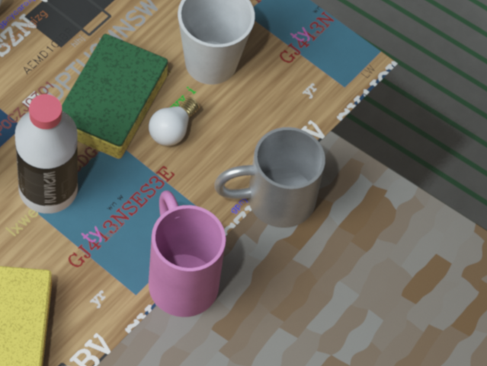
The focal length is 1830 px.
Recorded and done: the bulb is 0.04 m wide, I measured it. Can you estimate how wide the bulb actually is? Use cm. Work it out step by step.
Real size ≈ 4.0 cm (from the question)
Answer: 4.0 cm
